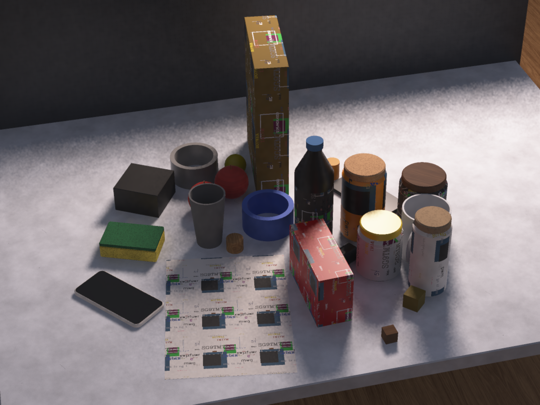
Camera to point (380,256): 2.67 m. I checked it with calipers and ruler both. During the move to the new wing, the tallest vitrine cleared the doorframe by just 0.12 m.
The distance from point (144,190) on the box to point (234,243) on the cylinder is 0.29 m.
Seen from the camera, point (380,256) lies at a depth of 2.67 m.
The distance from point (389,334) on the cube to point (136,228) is 0.69 m.
